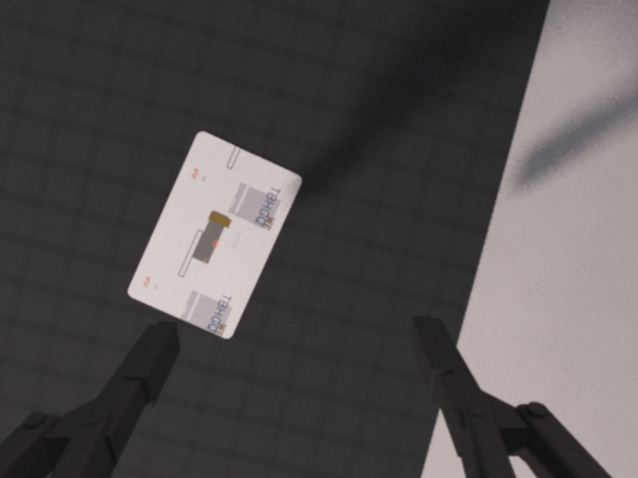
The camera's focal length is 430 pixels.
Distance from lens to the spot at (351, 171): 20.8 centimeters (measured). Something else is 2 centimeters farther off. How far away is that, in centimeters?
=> 22.8
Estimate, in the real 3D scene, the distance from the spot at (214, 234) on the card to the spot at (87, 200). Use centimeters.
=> 6.2
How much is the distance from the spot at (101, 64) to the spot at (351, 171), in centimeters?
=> 12.7
